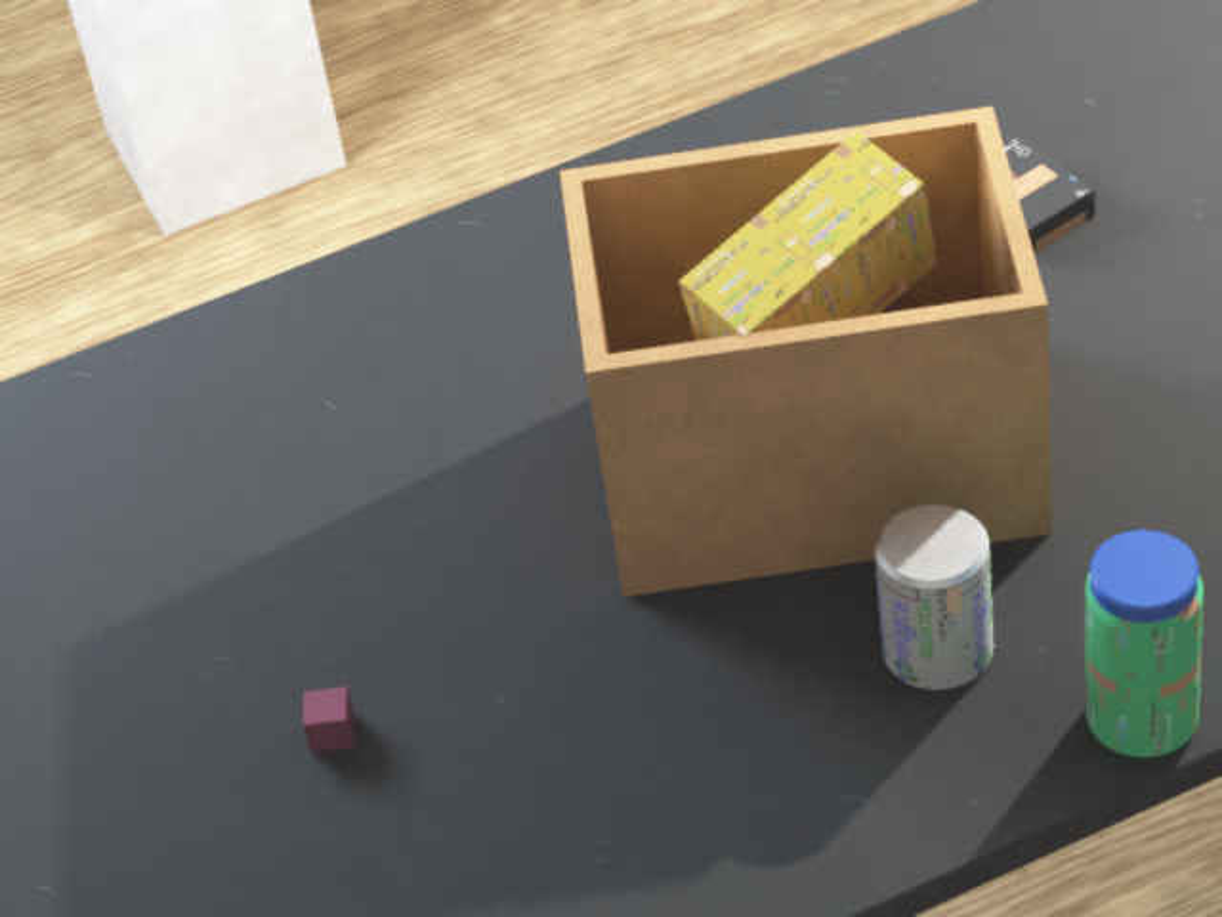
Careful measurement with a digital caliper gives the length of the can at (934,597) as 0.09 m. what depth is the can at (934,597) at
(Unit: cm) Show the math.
Actual span ≈ 9.0 cm (given)
Edge pixels: (928, 504), (941, 687)
Span in pixels = √((941 - 928)² + (687 - 504)²) = 183 px
Focal length ≈ 3180 px
Distance = focal length · actual span / span in pixels = 3180 · 9.0 / 183 = 156.4 cm
